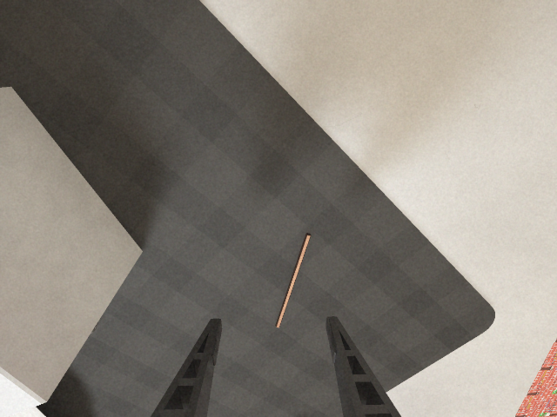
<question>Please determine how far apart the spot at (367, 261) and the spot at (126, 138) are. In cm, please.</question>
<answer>14.6 cm</answer>
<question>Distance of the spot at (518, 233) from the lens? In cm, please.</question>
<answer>18 cm</answer>
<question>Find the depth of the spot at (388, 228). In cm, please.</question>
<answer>17.3 cm</answer>
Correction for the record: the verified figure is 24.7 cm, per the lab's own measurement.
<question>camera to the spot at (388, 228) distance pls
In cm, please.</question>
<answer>24.7 cm</answer>
